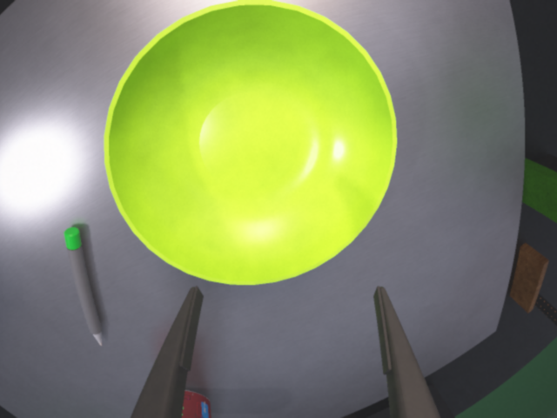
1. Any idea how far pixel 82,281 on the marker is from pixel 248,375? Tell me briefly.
Close to 222mm.
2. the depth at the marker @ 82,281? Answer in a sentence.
It's 209mm away.
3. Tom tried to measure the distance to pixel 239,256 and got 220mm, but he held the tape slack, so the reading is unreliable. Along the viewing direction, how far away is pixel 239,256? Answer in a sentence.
Pixel 239,256 sits about 206mm away.
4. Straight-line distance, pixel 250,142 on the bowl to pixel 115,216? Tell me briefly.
Somewhere around 120mm.
